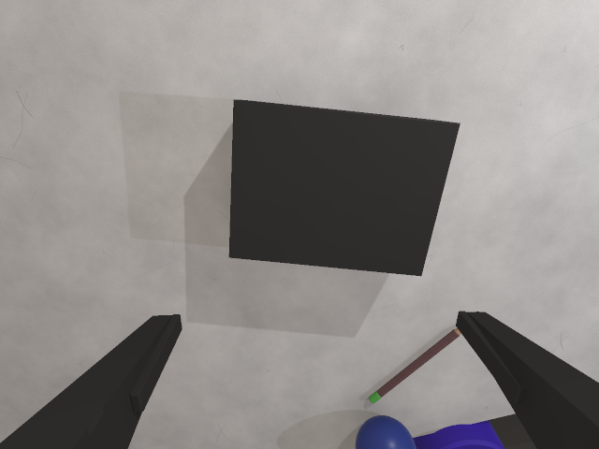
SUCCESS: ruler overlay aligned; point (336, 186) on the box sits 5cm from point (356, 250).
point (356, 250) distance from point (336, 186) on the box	5cm
